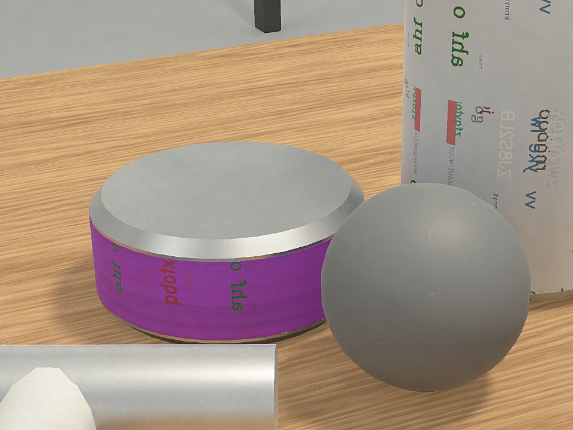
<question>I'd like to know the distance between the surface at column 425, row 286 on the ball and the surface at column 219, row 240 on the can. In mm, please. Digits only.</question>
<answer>66</answer>
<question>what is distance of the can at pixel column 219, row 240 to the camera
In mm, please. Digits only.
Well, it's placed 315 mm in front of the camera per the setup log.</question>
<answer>315</answer>
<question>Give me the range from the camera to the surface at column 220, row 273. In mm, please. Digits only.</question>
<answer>315</answer>
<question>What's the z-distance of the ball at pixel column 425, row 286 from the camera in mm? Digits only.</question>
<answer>276</answer>
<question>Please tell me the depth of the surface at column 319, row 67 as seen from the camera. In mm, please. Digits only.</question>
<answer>579</answer>
